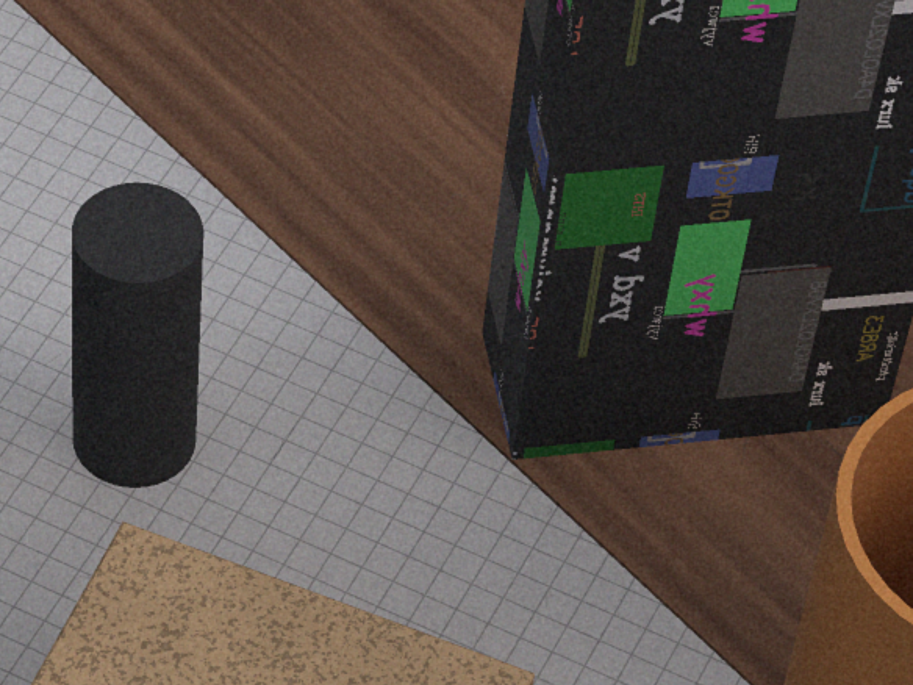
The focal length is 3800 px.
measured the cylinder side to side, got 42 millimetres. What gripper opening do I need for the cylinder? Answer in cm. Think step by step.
Real span ~ 4.2 cm, as given
Answer: 4.2 cm
